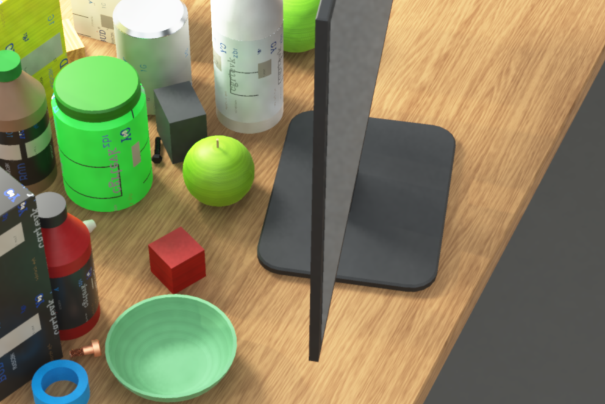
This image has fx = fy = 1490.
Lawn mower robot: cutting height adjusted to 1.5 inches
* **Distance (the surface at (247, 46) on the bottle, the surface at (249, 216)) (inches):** 6.4
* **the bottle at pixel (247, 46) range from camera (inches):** 56.5
